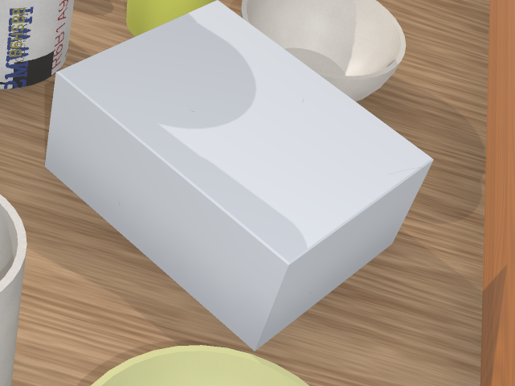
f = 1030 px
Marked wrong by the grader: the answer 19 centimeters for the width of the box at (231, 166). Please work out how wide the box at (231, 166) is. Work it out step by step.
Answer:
Distance ≈ 50.9 cm
Endpoints: (109, 48), (359, 268)
Apparent size = √((359 − 109)² + (268 − 48)²) = 333 px
True size = distance × apparent size / focal length = 50.9 × 333 / 1030 = 16.5 cm
